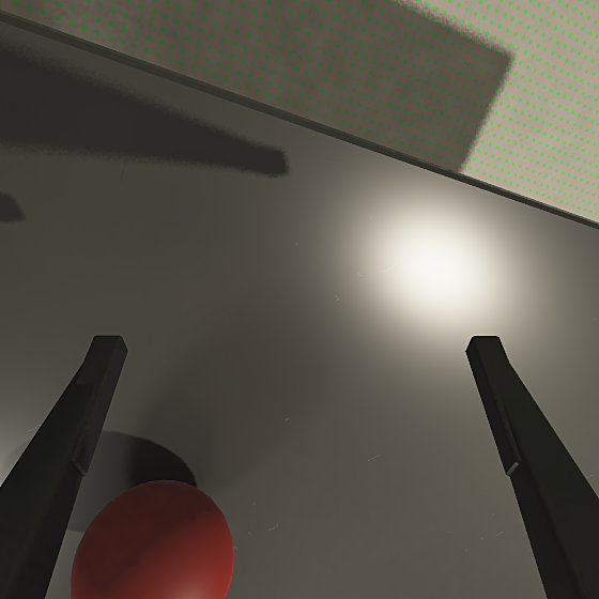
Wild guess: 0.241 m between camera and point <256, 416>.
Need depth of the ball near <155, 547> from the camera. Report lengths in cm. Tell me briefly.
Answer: Maybe 16.8 cm.
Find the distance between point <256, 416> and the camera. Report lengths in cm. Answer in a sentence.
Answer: It's roughly 21 cm from the lens.
